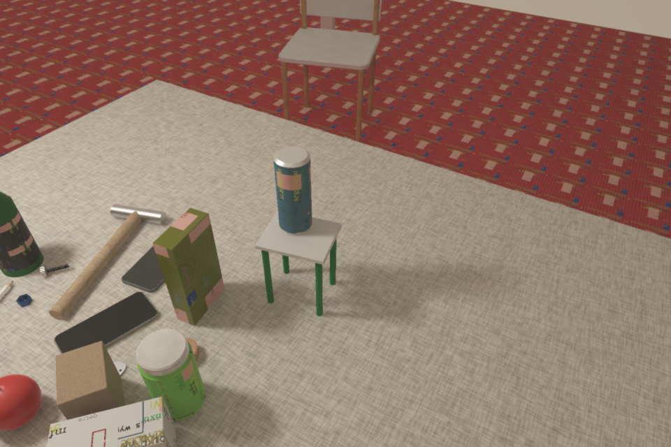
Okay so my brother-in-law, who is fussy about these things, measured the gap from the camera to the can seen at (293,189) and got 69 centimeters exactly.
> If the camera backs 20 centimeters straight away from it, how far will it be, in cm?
89 centimeters.
